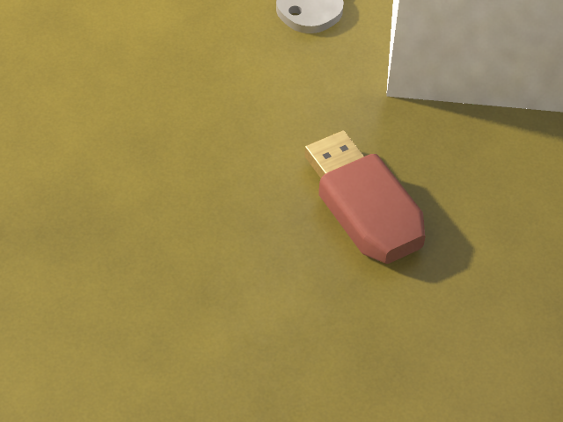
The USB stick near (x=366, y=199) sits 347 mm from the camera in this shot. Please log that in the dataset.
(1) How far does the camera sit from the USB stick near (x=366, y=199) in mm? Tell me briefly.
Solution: No need to estimate: it's 347 mm.
